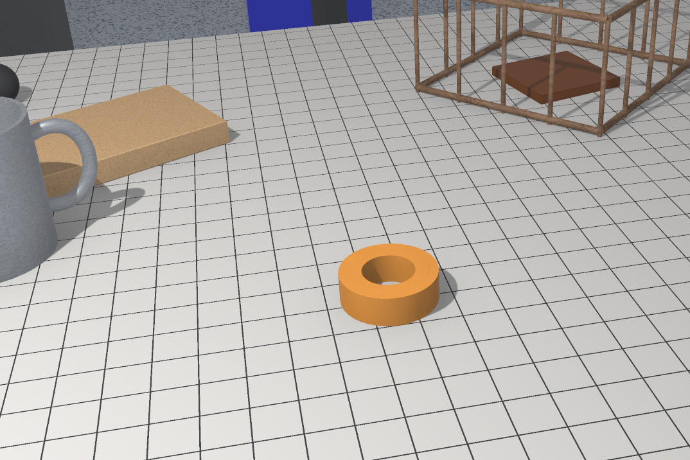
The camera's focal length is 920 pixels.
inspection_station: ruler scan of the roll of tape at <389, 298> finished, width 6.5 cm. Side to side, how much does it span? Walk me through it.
Physical size ≈ 6.5 cm (as stated)
No estimate is needed, so the answer is 6.5 cm.
